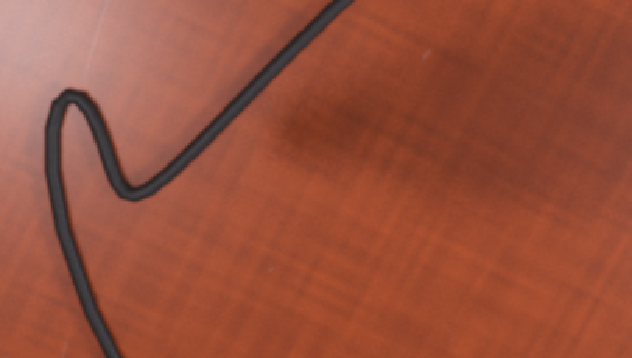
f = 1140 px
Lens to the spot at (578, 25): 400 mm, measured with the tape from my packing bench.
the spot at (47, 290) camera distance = 403 mm.
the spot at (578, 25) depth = 400 mm.
